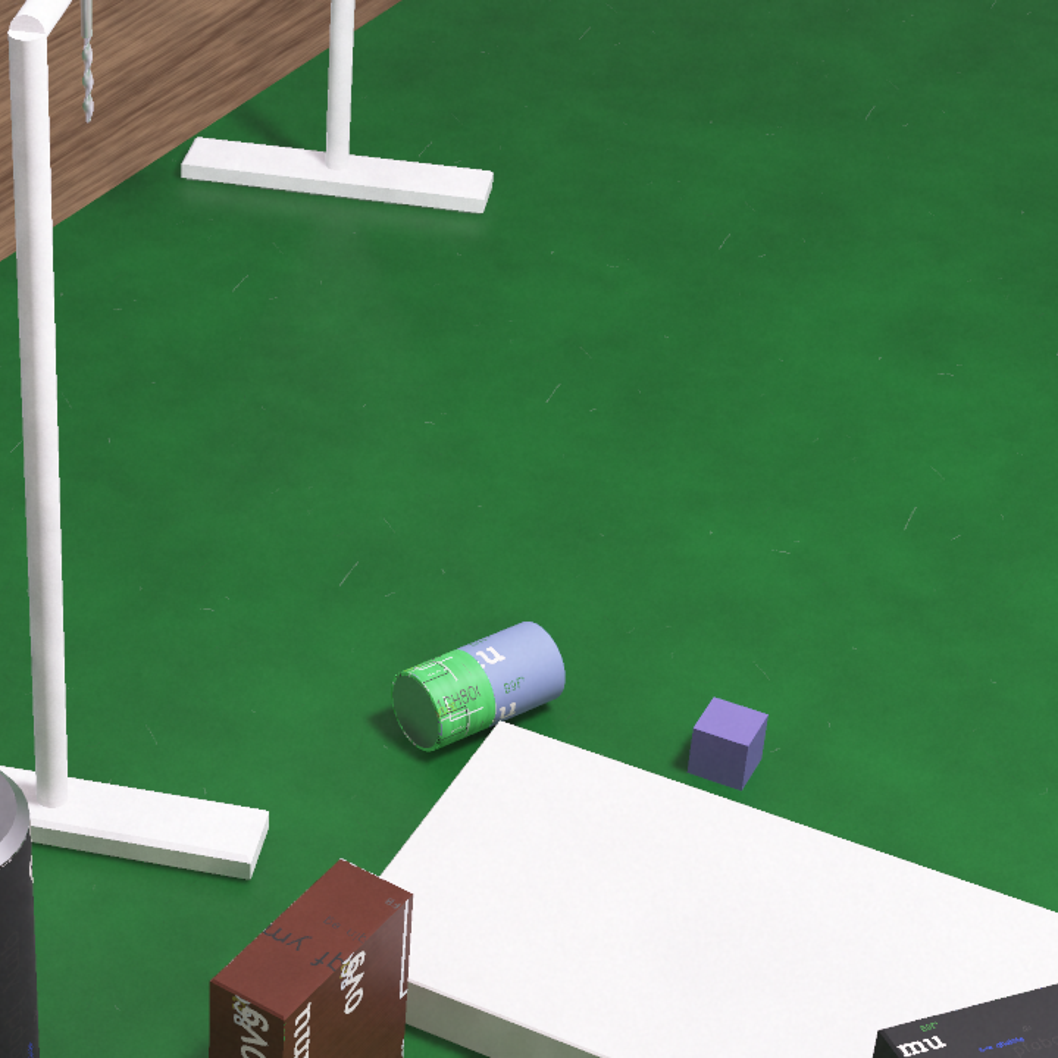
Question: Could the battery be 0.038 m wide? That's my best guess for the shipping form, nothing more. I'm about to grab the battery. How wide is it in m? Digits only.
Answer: 0.032

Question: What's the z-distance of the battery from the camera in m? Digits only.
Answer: 1.086

